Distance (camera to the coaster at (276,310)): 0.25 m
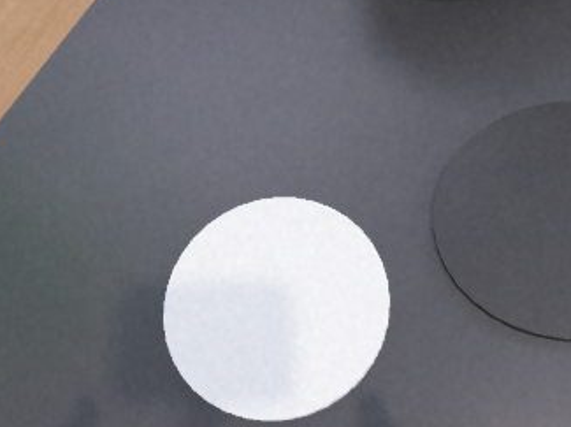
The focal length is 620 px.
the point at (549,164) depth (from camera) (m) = 0.25
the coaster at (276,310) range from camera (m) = 0.25
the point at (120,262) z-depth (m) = 0.28
